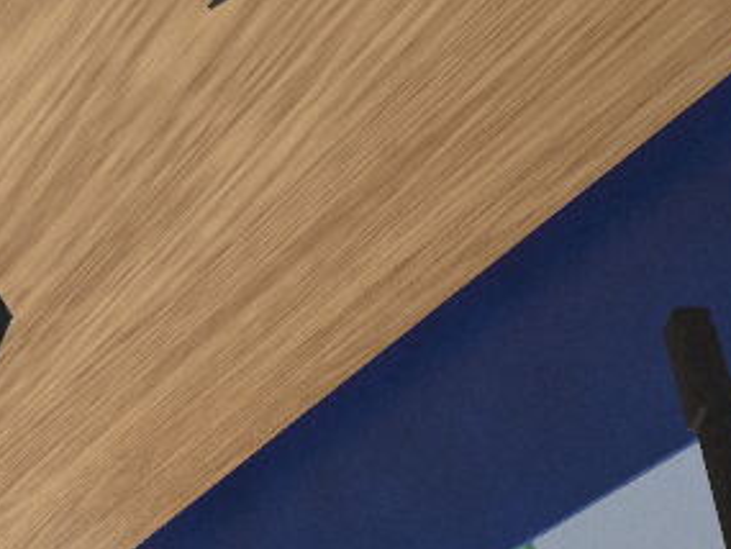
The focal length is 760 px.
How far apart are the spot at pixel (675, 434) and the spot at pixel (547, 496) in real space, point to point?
Straight line: 84mm.
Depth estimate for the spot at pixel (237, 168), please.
About 276mm from the camera.
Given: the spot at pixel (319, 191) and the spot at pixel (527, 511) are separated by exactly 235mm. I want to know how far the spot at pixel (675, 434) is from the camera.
That's 382mm.
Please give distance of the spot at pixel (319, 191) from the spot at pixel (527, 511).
Straight line: 235mm.
